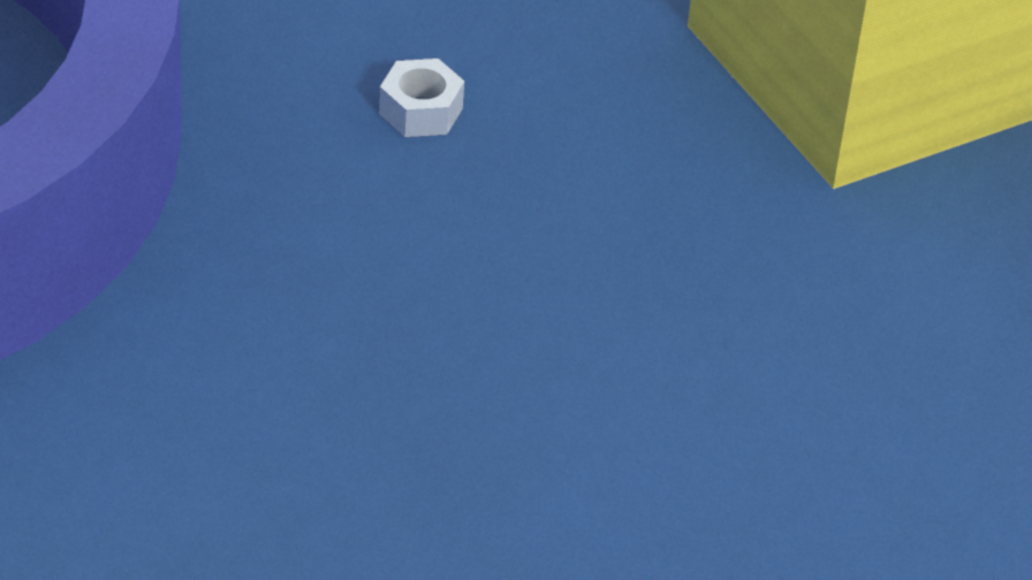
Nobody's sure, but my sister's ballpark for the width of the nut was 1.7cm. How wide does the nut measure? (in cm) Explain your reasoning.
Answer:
Distance from the camera ≈ 41.7 cm
Edges: (380, 97), (462, 97)
Span in the image = 462 − 380 = 82 px
Focal length ≈ 3200 px
Physical span = distance from the camera × span in the image ÷ focal length = 41.7 × 82 ÷ 3200 = 1.1 cm
